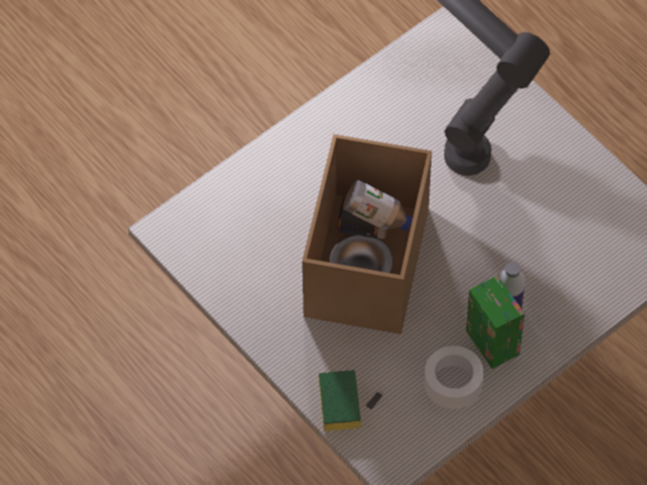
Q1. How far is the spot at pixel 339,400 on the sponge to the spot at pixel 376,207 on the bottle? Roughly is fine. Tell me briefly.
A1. Approximately 0.4m.

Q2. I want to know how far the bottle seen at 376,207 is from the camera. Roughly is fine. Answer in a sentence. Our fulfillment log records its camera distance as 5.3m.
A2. The stated value is 5.3m.

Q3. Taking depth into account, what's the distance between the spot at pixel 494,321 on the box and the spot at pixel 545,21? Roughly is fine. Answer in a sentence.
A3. It comes to 1.6m.

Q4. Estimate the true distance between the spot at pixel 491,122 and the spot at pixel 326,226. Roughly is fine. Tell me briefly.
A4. 0.4m

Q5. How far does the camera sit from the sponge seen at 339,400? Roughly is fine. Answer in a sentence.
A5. It's 5.2m away.

